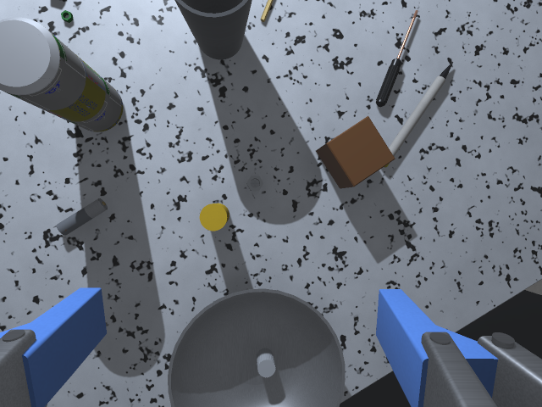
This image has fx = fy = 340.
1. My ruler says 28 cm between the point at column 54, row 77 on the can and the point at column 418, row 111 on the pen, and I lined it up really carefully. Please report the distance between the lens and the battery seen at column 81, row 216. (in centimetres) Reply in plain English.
The camera sees the battery seen at column 81, row 216 at a depth of 27.9 cm.
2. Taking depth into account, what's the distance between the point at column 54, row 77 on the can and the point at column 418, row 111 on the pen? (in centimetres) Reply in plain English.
The distance from the point at column 54, row 77 on the can to the point at column 418, row 111 on the pen is 28 cm.
